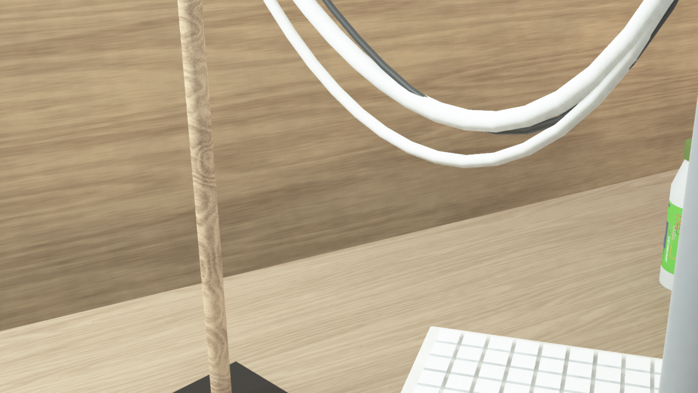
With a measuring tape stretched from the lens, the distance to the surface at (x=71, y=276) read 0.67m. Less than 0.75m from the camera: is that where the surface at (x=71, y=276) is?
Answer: yep
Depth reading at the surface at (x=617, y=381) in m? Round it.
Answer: 0.48m.
